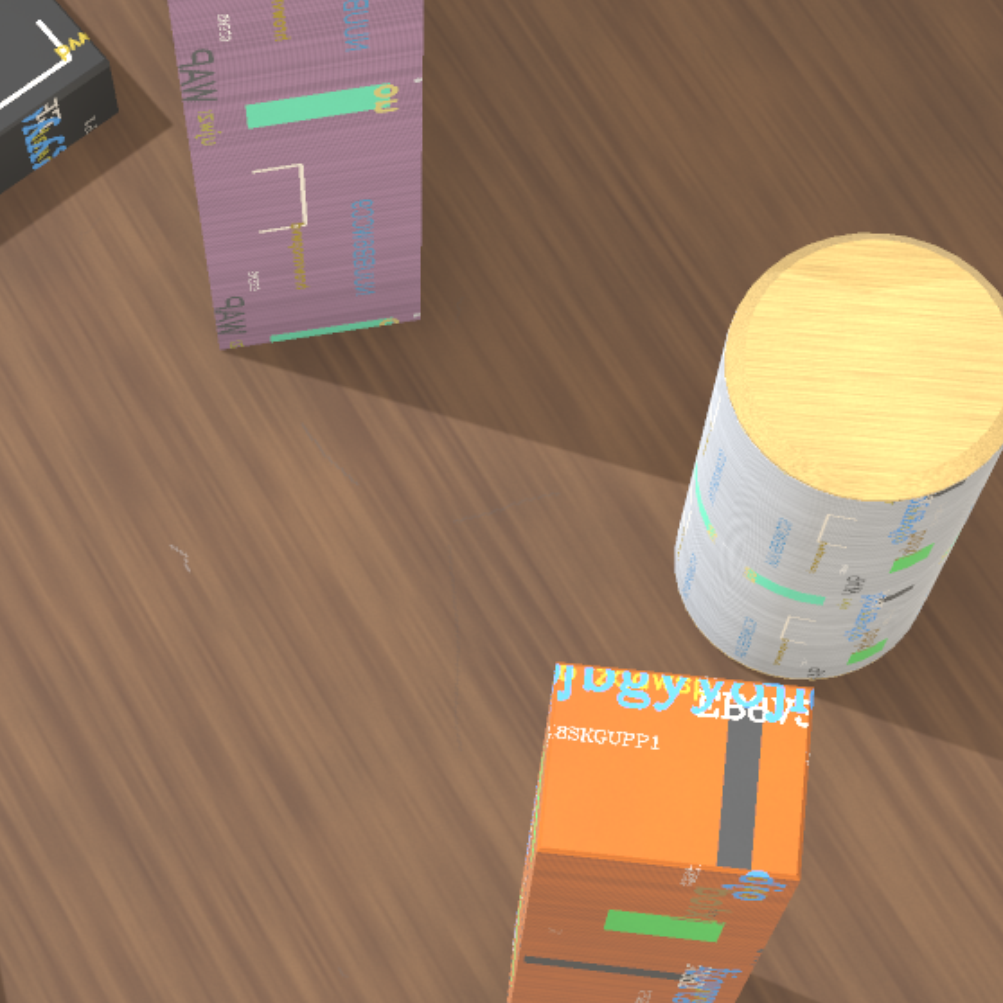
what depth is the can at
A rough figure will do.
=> Approximately 56 centimetres.
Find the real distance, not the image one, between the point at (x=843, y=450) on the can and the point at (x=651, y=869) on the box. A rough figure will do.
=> Approximately 15 centimetres.
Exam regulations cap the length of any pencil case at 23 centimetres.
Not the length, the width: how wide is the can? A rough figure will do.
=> Approximately 7 centimetres.
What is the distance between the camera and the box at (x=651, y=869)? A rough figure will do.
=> Approximately 46 centimetres.
